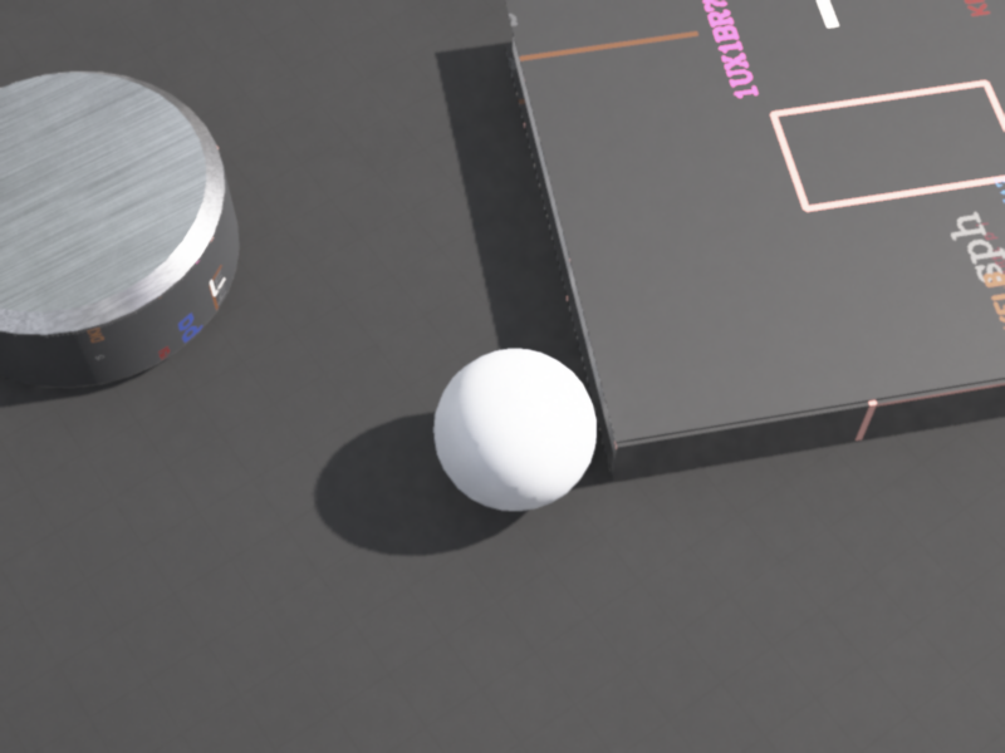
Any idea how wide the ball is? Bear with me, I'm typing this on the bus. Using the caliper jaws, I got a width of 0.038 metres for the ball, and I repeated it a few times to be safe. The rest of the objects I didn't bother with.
0.038 metres

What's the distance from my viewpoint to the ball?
0.362 metres

